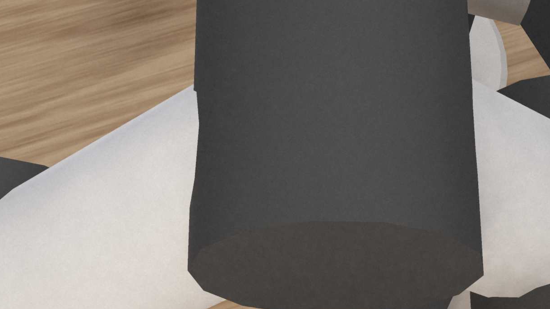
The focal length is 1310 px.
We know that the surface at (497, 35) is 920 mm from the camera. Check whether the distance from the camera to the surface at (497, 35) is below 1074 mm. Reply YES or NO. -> YES
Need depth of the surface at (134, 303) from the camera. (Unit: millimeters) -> about 554 mm
